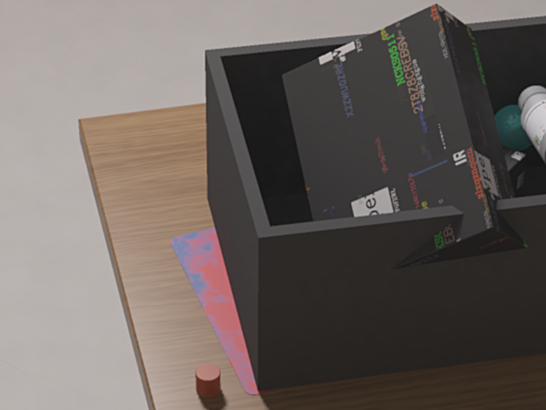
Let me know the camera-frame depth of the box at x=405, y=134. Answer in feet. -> Depth: 5ft.
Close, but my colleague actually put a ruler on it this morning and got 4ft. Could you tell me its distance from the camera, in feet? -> 4ft, as you mentioned.
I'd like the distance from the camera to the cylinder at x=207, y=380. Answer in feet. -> 4ft.
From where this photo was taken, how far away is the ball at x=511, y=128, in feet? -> It's 4ft away.
